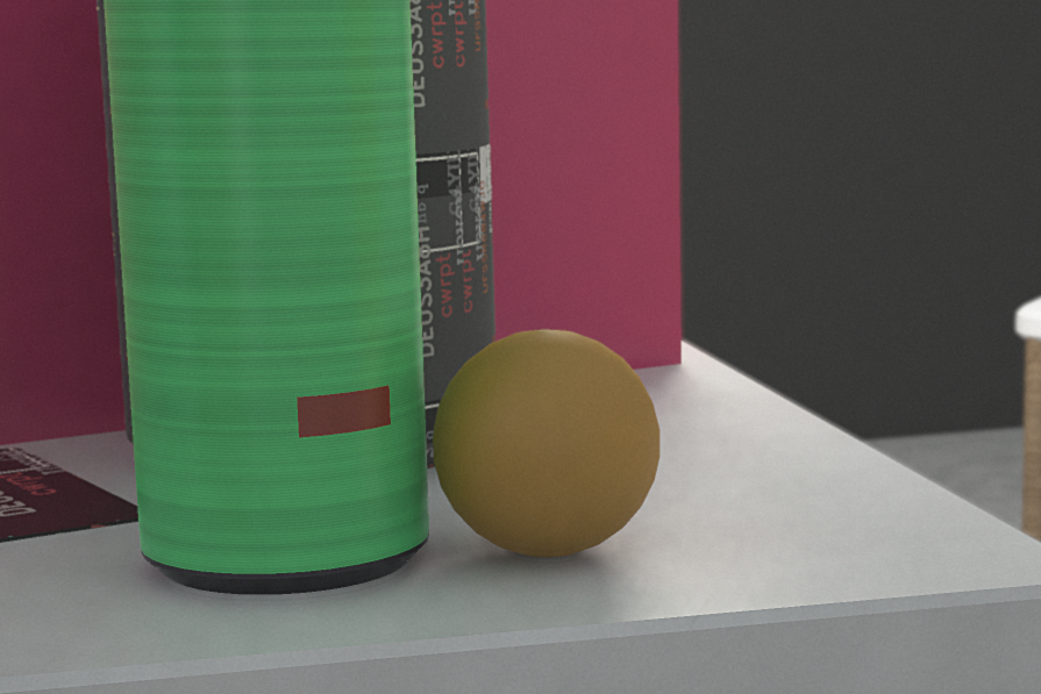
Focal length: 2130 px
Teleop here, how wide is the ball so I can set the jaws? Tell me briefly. That'd be about 4.2 centimeters.
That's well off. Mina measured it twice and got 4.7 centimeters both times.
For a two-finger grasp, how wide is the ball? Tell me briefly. 4.7 centimeters
